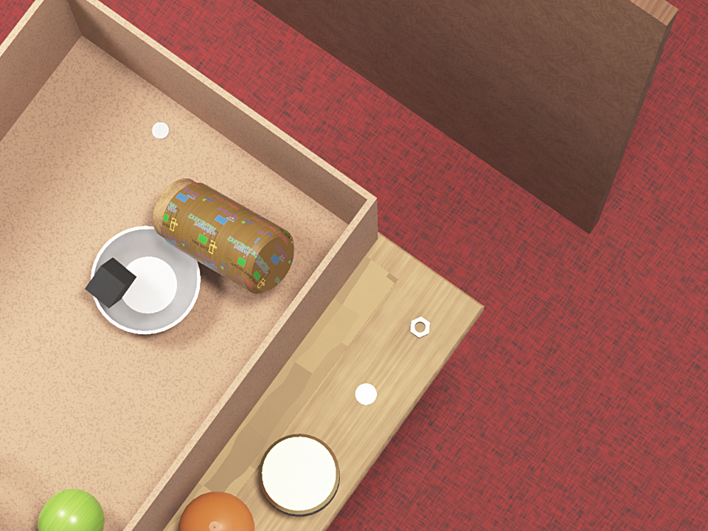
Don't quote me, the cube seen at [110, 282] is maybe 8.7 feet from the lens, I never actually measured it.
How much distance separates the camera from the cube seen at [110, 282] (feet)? Roughly 9.7 feet.
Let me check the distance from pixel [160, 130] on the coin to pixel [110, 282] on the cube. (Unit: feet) Roughly 0.6 feet.
